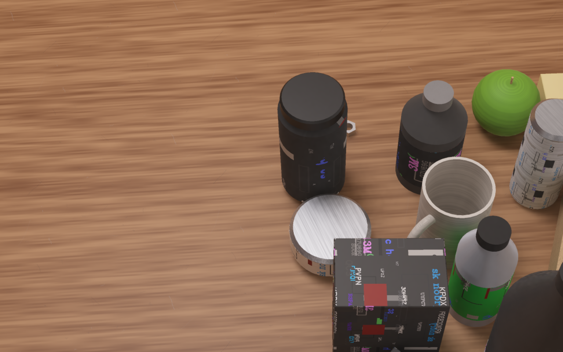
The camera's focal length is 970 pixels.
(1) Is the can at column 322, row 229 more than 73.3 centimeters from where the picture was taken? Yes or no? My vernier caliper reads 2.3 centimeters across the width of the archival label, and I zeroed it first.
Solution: Yes.
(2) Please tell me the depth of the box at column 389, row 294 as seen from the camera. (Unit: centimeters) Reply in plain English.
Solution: Close to 82 centimeters.
